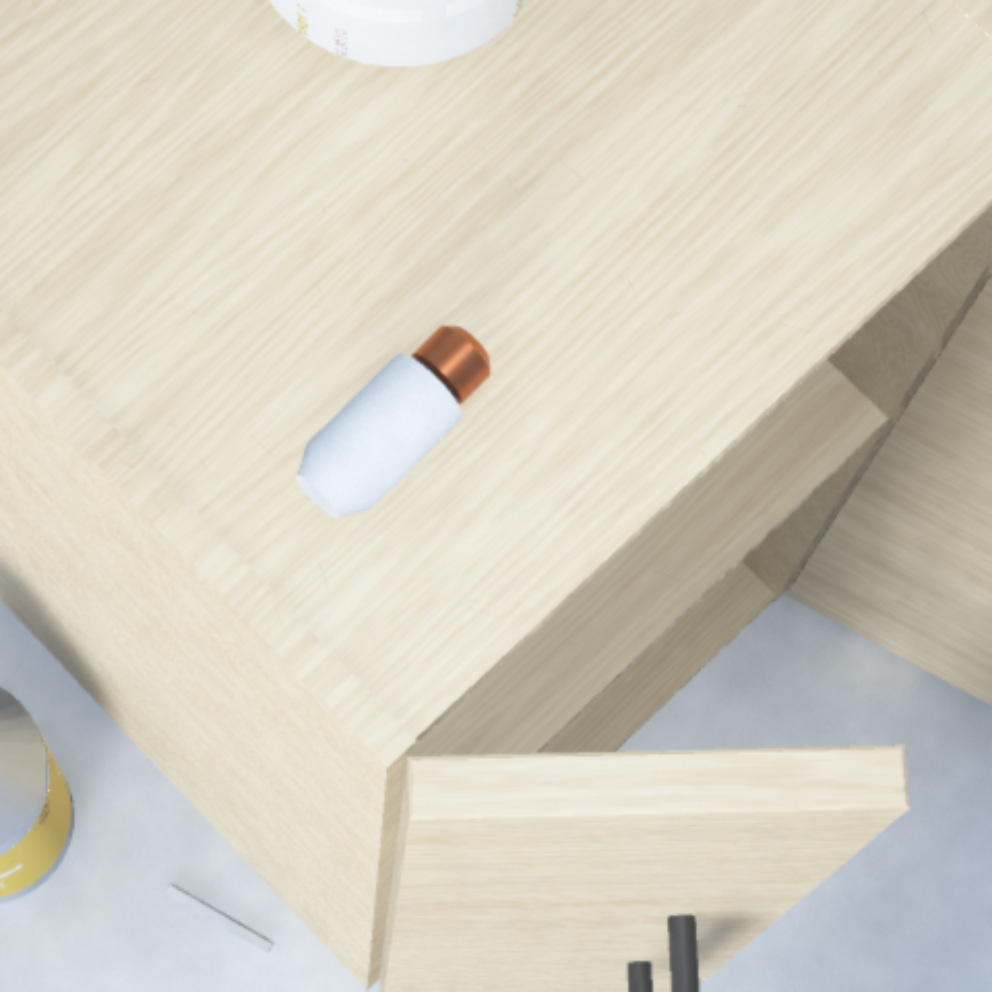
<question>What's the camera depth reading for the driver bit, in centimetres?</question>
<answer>approximately 111.7 centimetres</answer>
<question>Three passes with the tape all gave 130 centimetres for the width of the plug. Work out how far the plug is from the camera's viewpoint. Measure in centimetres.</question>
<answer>approximately 63.7 centimetres</answer>
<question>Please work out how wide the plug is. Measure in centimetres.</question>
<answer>About 2 centimetres, going by the photo. Is 130 centimetres a typo?</answer>
